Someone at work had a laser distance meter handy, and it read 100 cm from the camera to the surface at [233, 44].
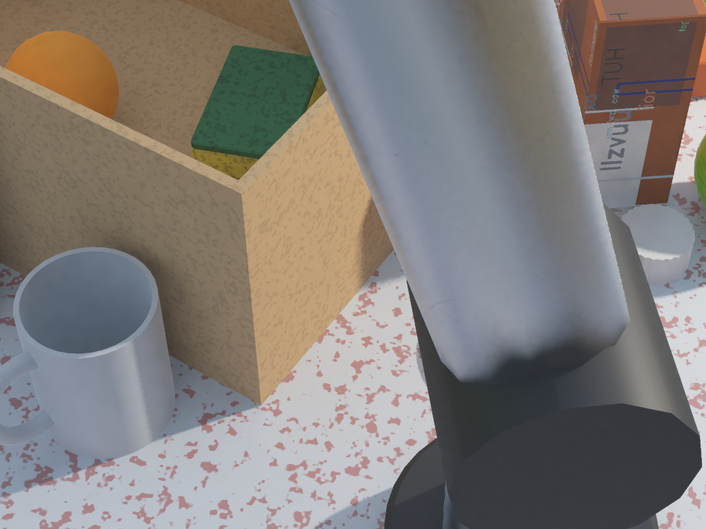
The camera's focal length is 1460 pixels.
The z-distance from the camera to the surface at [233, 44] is 100 cm.
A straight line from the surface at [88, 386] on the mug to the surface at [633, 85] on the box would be 35 cm long.
